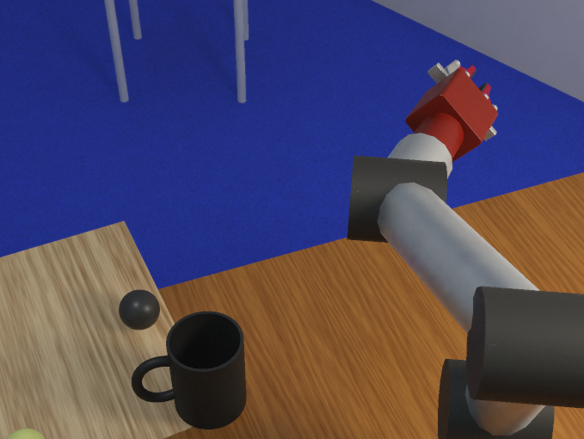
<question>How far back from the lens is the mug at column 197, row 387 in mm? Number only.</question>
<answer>774</answer>
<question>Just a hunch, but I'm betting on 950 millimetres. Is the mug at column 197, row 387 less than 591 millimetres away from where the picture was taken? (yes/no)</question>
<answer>No</answer>
